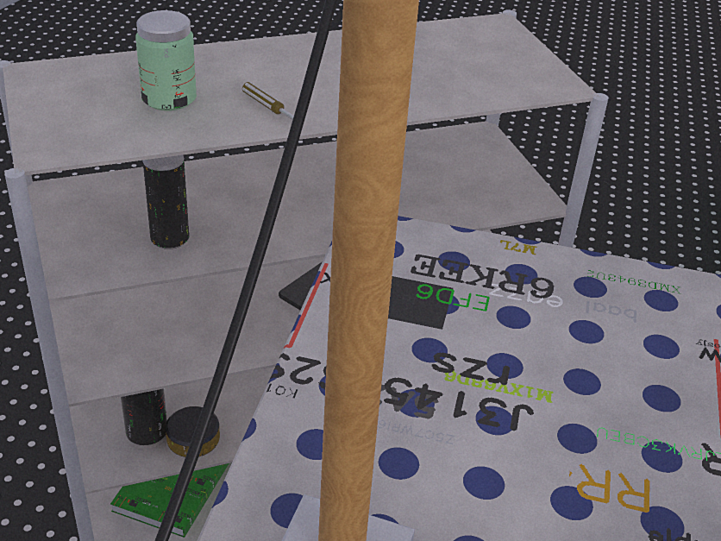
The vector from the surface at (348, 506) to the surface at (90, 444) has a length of 111 centimeters.
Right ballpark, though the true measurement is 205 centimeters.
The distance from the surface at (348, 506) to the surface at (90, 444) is 205 centimeters.
